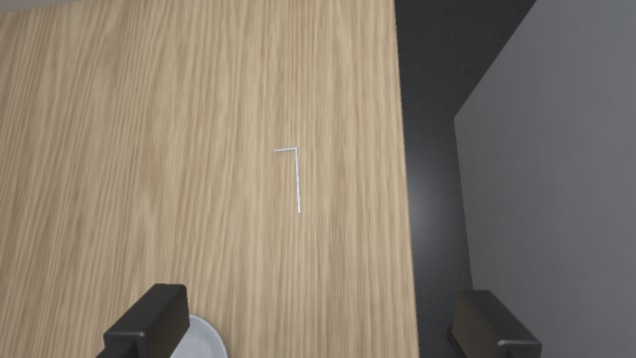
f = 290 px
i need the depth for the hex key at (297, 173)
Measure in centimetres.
The hex key at (297, 173) has a depth from the camera of 35 cm.
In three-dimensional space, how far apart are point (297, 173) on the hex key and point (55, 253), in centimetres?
A string stretched from point (297, 173) on the hex key to point (55, 253) would measure 34.7 cm.
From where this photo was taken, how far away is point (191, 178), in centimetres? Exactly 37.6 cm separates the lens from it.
The depth of point (191, 178) is 37.6 cm.
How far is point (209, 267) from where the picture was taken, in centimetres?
The distance from the camera to point (209, 267) is 34.6 cm.
